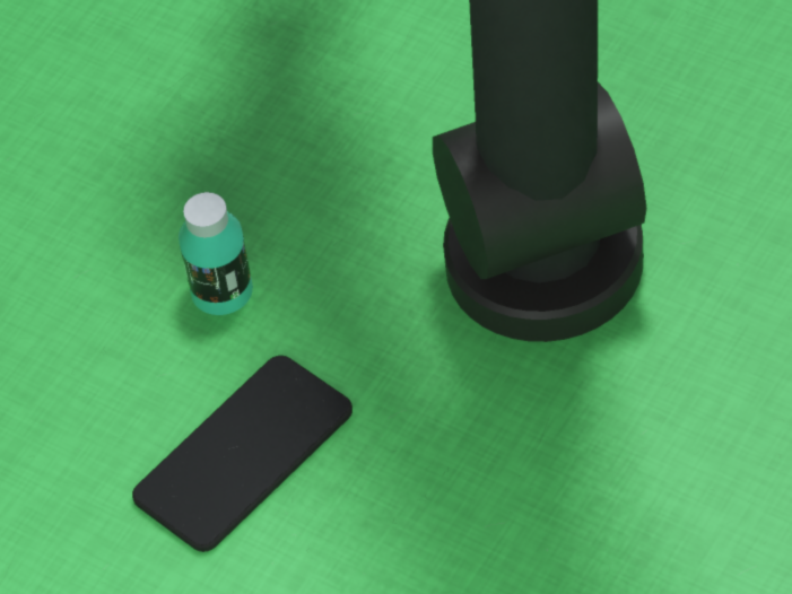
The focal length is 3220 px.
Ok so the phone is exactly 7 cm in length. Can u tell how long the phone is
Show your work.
Physical span ≈ 7.0 cm (your figure)
So the length is 7.0 cm.
